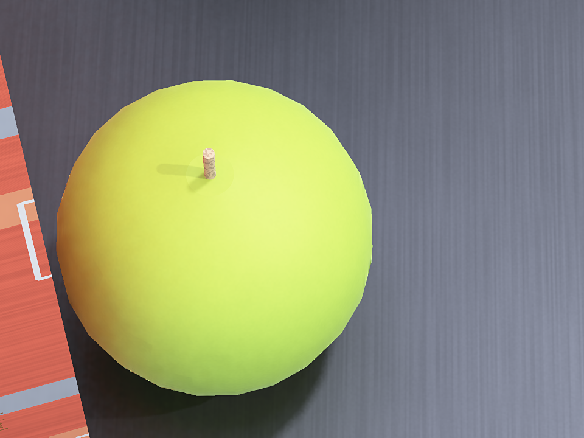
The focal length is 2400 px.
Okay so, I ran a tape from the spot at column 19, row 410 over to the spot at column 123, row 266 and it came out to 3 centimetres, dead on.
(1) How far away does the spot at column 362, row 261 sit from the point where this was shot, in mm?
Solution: 419 millimetres
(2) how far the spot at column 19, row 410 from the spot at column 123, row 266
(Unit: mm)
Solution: 30 millimetres
